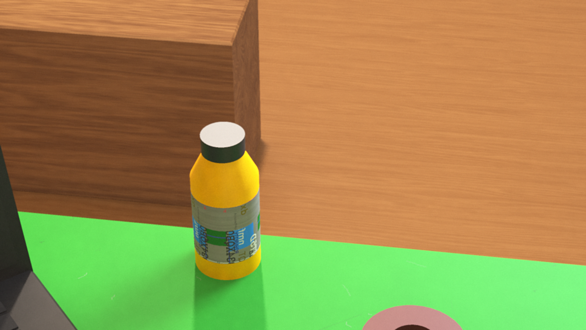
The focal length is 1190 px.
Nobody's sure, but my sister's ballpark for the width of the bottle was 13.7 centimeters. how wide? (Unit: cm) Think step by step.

Depth: about 81.1 cm
Edge pixels: (191, 202), (259, 199)
Apparent size = sqrt((259 - 191)^2 + (202 - 199)^2) = 68 px
Physical size = depth * apparent size / focal length = 81.1 * 68 / 1190 = 4.6 cm
